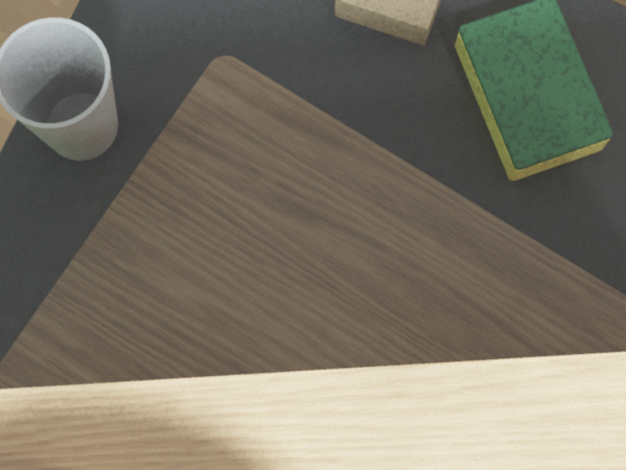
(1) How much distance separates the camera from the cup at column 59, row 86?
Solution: around 0.869 m
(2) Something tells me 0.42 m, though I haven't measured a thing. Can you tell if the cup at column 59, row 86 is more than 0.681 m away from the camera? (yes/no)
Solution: yes
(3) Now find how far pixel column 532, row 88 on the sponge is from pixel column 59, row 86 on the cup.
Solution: around 0.316 m
